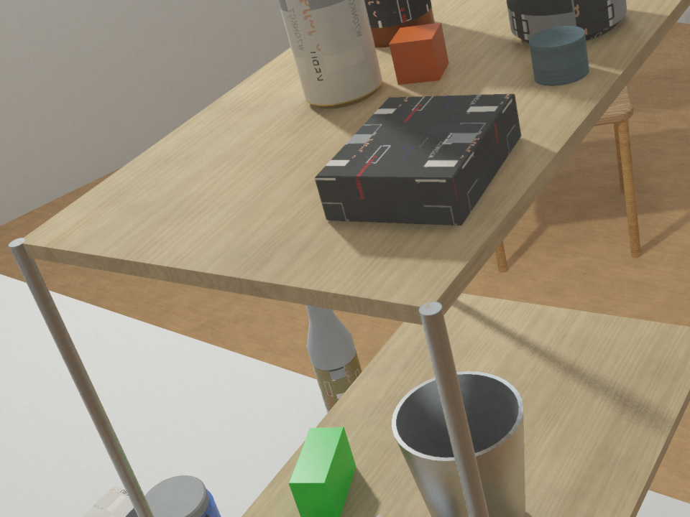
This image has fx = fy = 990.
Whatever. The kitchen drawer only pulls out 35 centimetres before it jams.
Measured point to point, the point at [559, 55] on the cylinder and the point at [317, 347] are 73 centimetres apart.
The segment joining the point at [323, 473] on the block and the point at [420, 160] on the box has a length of 33 centimetres.
